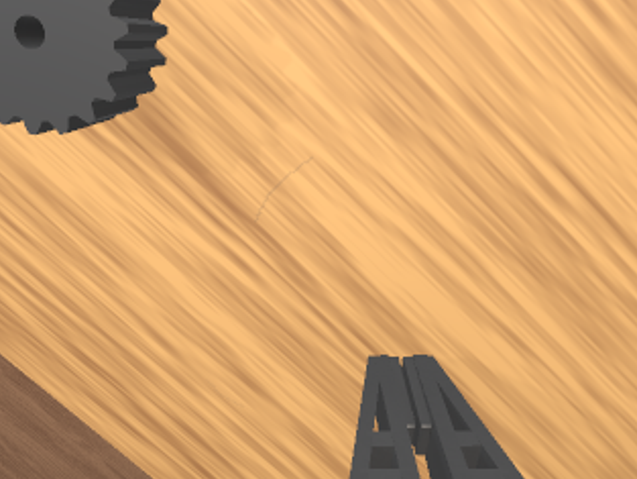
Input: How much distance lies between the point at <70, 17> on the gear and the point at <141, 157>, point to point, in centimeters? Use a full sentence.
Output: Measured point to point, the point at <70, 17> on the gear and the point at <141, 157> are 3.8 centimeters apart.
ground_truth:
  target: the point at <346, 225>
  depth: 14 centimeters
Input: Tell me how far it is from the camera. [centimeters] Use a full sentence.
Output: The distance from the camera to the point at <346, 225> is 14 centimeters.
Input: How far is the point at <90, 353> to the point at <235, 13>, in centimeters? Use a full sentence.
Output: The straight-line distance between the point at <90, 353> and the point at <235, 13> is 10.7 centimeters.
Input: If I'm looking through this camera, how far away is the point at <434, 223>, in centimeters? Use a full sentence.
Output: The distance between the lens and the point at <434, 223> is 13.8 centimeters.
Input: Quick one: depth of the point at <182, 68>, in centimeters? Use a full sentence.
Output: The range from the camera to the point at <182, 68> is 12.9 centimeters.
